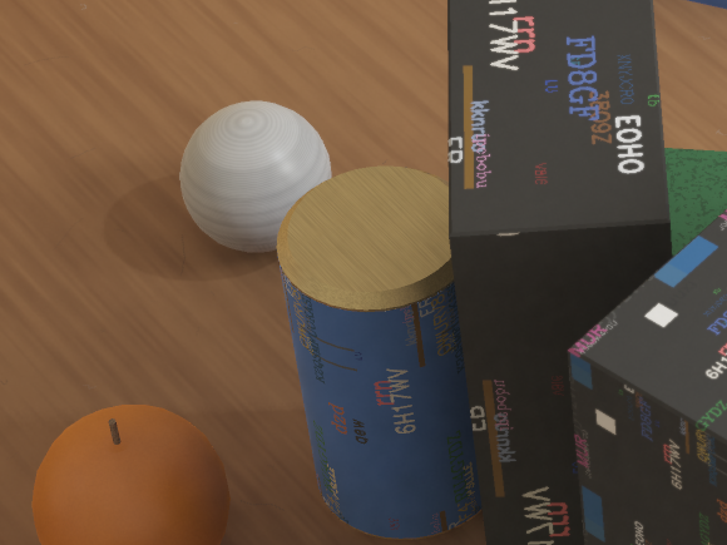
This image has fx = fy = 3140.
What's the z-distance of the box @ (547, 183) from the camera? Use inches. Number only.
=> 32
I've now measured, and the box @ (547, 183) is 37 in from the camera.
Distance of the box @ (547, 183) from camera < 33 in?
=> No
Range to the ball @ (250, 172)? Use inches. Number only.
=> 52
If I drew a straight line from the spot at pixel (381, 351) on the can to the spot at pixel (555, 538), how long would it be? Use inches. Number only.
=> 7
